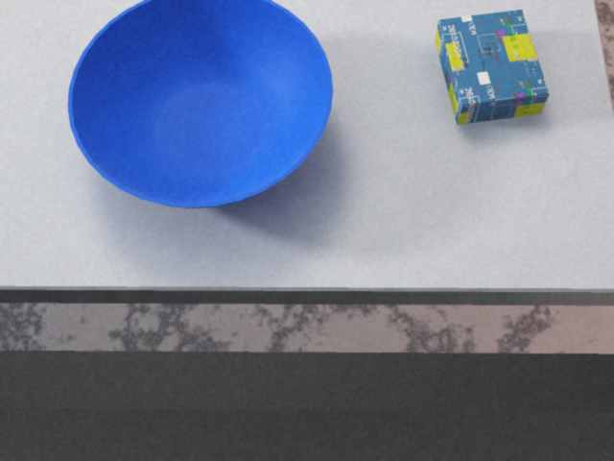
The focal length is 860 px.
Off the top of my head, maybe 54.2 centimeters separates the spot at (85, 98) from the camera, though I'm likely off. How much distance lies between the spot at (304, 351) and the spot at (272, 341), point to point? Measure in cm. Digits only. 4.7
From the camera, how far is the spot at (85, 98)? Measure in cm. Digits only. 61.9
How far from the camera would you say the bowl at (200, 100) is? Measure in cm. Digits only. 66
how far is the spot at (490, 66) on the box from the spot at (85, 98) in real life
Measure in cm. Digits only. 29.8
